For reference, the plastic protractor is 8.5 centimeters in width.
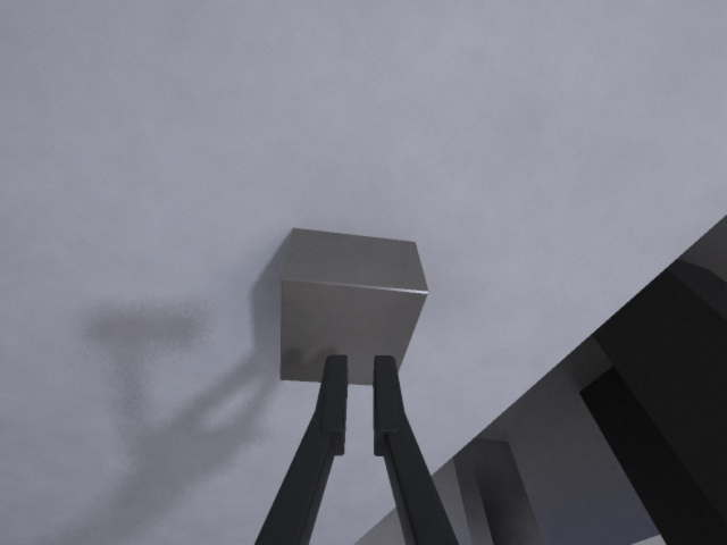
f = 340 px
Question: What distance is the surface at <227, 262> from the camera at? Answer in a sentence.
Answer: The z-distance from the camera to the surface at <227, 262> is 20.6 centimeters.

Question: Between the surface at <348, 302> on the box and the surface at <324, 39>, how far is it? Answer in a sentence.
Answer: The straight-line distance between the surface at <348, 302> on the box and the surface at <324, 39> is 11.3 centimeters.

